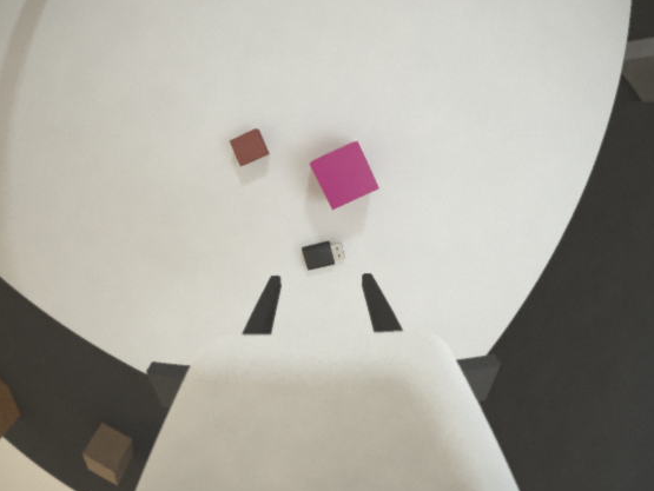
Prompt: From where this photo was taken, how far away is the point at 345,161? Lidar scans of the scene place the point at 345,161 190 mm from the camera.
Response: 190 mm

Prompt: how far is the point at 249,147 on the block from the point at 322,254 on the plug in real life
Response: About 98 mm

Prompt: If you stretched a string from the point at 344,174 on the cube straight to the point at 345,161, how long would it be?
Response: About 8 mm

